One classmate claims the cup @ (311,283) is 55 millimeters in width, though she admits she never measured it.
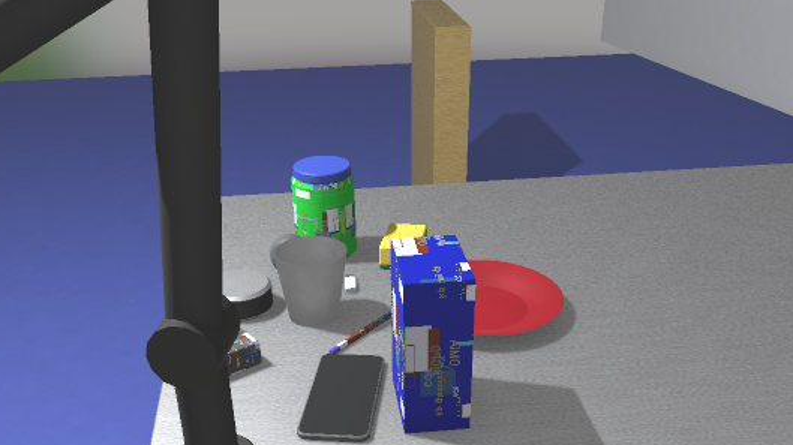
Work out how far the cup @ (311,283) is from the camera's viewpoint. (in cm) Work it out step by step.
Real size ≈ 7.3 cm
Edge pixels: (281, 280), (342, 280)
Size in pixels = 342 - 281 = 61 px
Focal length ≈ 830 px
Depth = focal length * real size / size in pixels = 830 * 7.3 / 61 = 99.3 cm
